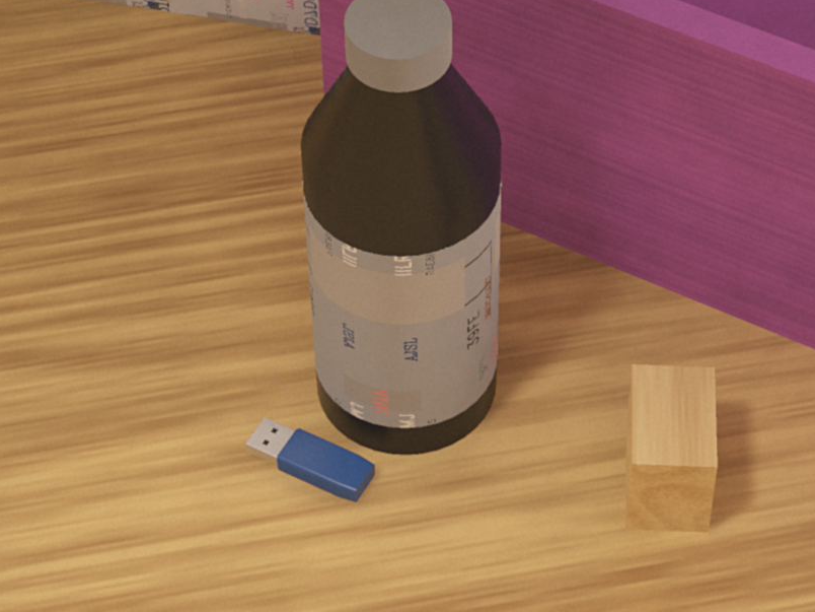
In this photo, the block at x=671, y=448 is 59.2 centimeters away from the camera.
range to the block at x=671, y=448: 59.2 centimeters.
